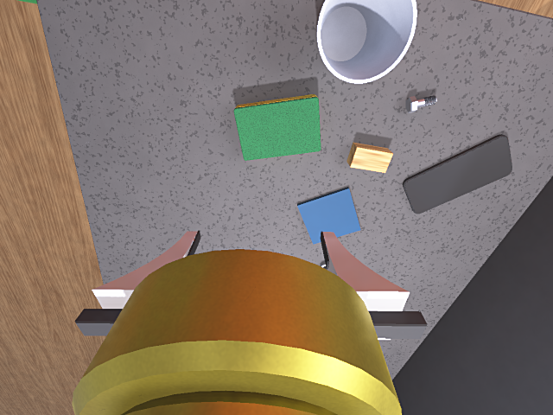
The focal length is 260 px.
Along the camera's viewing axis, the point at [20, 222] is 1272 millimeters out.
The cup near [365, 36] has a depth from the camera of 319 millimeters.
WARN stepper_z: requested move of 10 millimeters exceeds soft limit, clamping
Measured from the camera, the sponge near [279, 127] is 351 millimeters away.
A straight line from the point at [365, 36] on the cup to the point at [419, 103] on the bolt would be 112 millimeters long.
